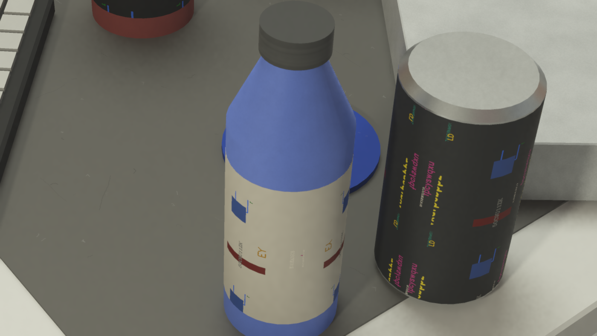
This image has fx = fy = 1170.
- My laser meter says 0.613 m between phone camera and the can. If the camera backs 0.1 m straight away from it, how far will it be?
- It works out to 0.713 m.
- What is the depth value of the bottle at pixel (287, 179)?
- The depth is 0.578 m.
